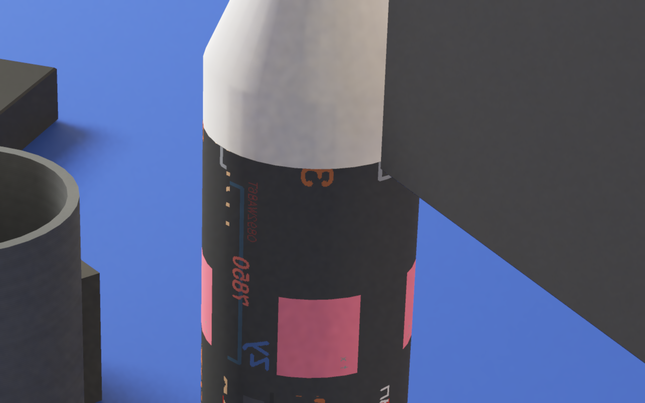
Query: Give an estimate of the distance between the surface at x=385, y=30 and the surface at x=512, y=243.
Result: 8.3 centimetres
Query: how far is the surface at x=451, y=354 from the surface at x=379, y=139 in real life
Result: 15.4 centimetres
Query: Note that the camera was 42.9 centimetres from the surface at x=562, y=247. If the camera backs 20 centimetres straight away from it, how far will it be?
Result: 62.9 centimetres
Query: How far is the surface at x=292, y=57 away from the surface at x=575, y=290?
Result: 10.6 centimetres
